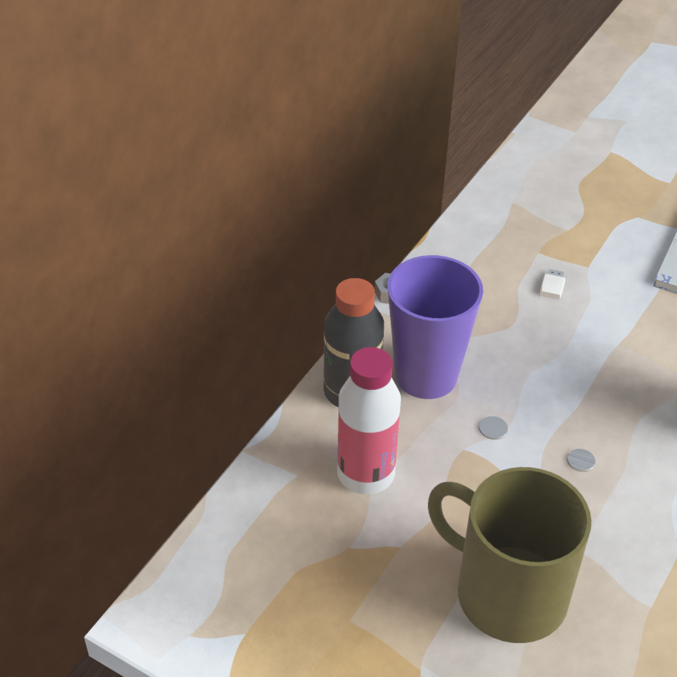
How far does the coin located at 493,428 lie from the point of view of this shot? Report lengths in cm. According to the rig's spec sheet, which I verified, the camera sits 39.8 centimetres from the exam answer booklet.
97.6

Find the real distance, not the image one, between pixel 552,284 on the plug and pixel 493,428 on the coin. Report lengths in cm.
17.9

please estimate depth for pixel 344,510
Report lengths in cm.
91.9

